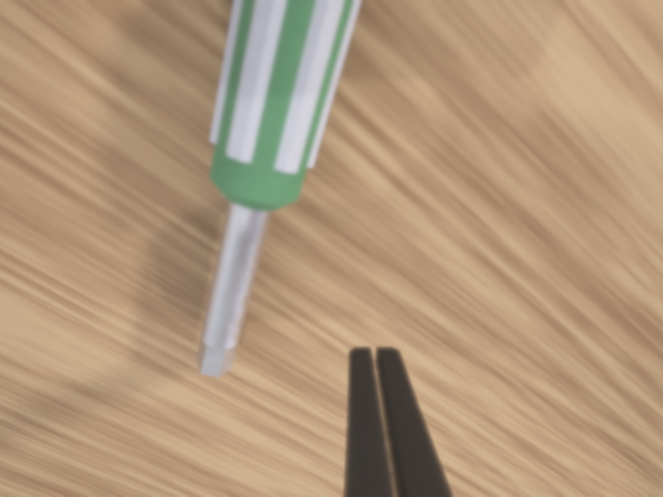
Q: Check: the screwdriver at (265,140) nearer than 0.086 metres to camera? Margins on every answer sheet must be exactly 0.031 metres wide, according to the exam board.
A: yes
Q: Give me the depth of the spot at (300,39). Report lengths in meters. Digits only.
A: 0.066
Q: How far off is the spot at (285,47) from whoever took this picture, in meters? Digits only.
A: 0.066
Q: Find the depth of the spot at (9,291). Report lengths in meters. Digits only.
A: 0.108
